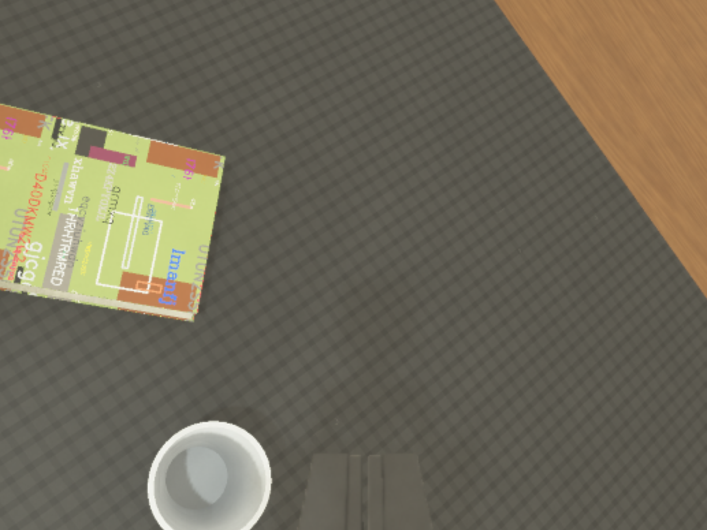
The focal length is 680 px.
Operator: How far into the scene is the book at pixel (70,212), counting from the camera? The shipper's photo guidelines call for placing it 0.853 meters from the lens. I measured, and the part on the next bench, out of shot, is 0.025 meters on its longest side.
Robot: 0.451 meters
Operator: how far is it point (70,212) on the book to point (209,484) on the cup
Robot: 0.202 meters
